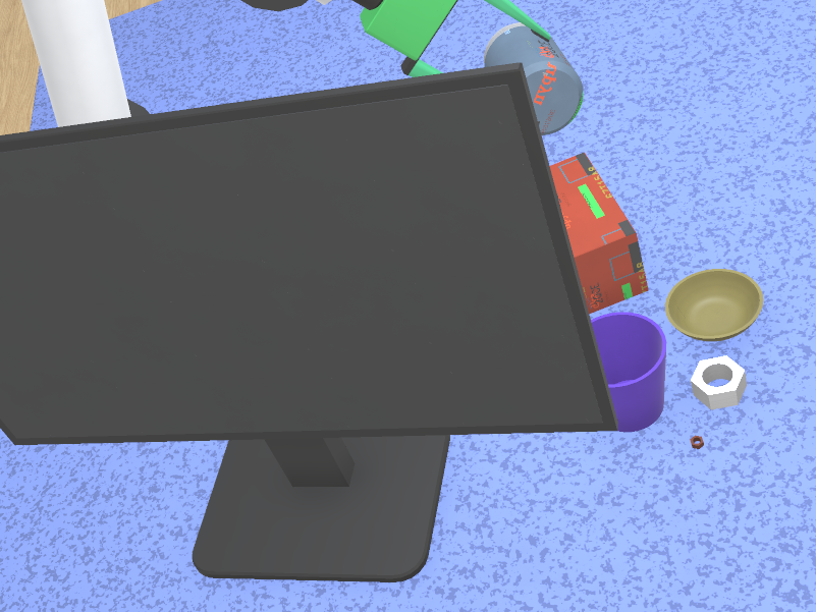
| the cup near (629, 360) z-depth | 106.3 cm |
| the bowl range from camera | 110.2 cm |
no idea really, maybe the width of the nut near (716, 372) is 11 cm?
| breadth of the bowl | 8.2 cm |
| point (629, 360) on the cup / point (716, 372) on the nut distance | 7.3 cm |
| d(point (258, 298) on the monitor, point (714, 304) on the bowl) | 44.4 cm |
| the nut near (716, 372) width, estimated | 4.3 cm |
